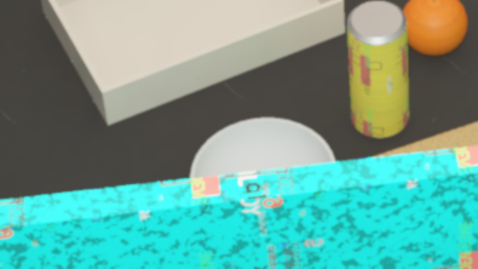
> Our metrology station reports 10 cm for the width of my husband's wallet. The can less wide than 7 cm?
yes
